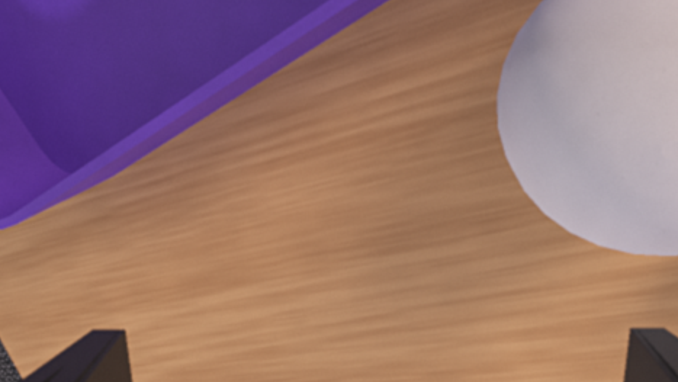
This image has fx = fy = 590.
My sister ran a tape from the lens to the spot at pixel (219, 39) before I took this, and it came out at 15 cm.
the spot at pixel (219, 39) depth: 15 cm
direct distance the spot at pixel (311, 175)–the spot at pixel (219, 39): 4.2 cm
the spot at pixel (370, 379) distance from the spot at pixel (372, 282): 3.3 cm
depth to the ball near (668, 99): 7.4 cm
